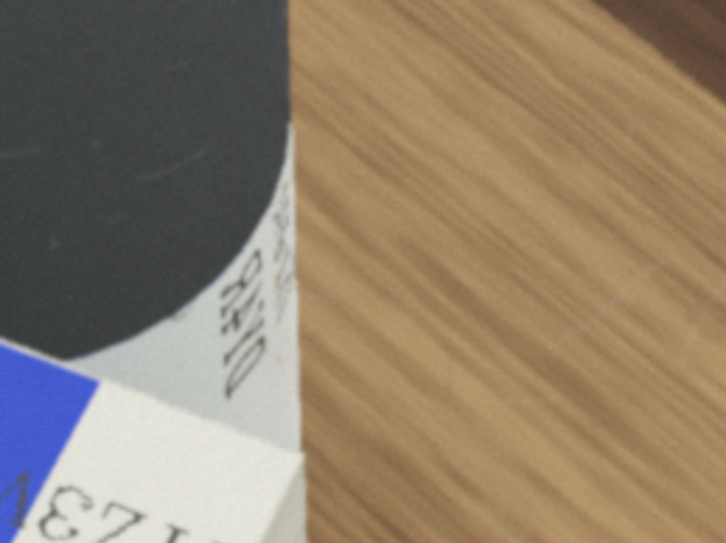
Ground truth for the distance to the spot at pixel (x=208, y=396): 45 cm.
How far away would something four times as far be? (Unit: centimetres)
180 cm
